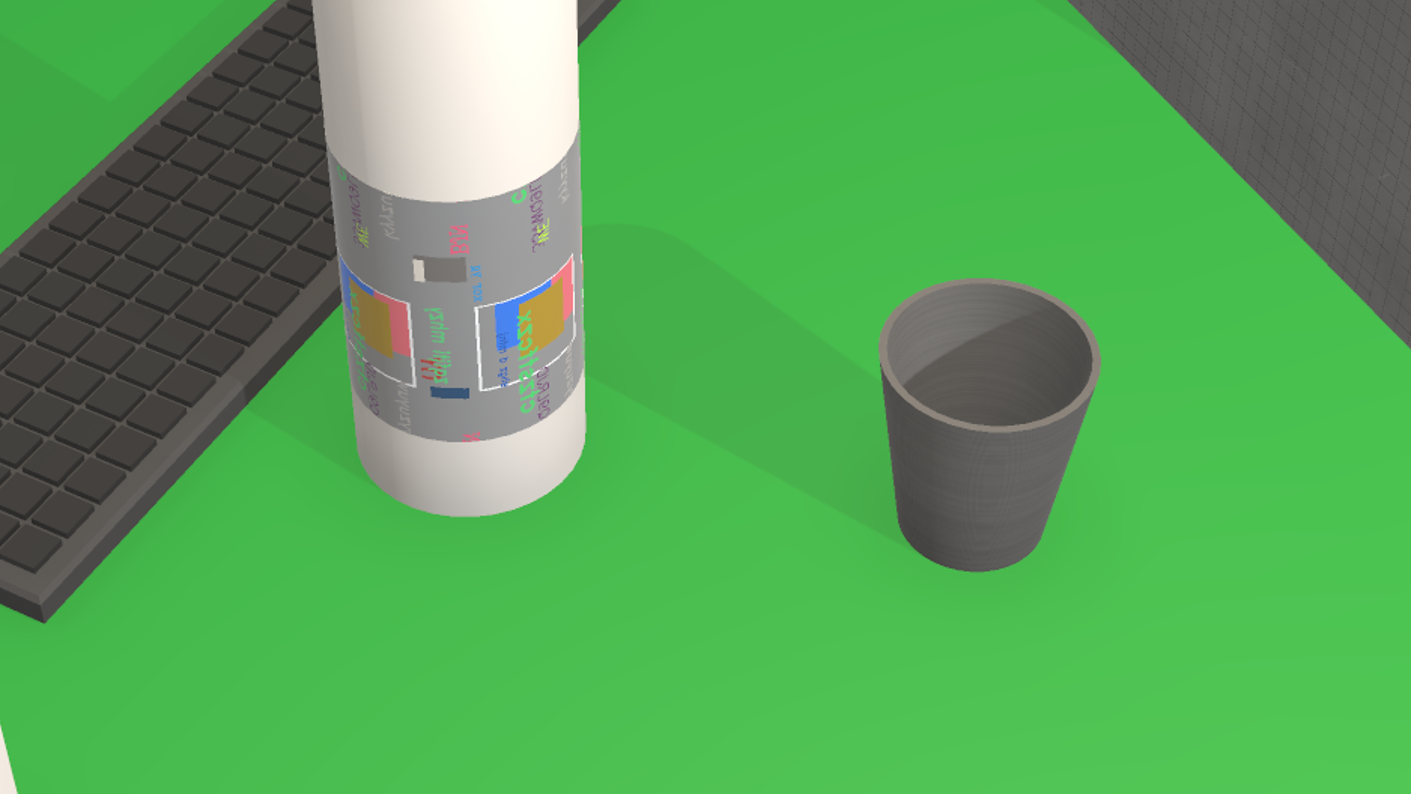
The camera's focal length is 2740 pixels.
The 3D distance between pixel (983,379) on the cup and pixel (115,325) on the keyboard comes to 339 millimeters.
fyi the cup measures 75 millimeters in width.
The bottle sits 953 millimeters from the camera.
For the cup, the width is 75 millimeters.
